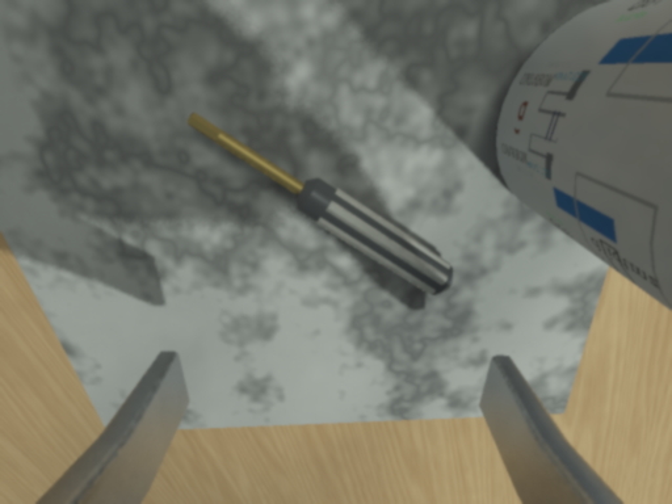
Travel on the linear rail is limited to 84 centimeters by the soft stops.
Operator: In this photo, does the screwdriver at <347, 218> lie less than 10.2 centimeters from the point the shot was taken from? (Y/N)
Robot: N
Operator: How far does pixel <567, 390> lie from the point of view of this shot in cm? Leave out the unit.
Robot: 17.4
